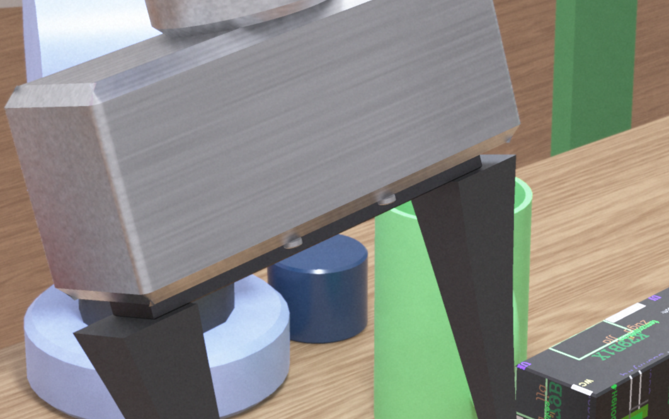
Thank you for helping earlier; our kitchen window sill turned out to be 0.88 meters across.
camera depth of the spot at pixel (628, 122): 2.876 meters
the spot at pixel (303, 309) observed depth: 1.164 meters
